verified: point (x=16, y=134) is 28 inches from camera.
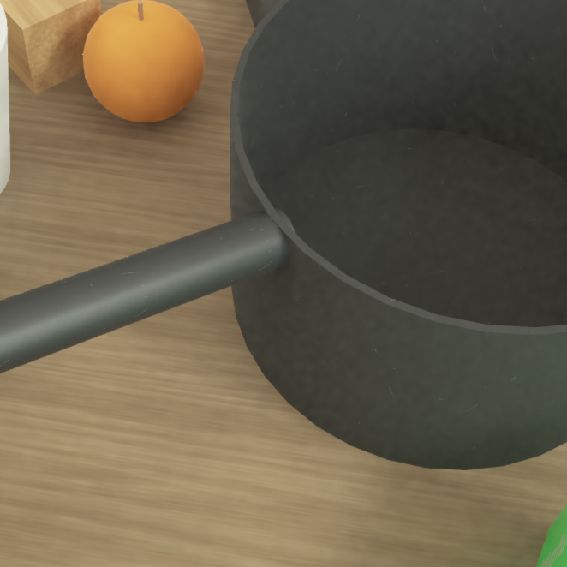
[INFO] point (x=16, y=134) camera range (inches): 28
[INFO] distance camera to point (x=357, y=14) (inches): 25
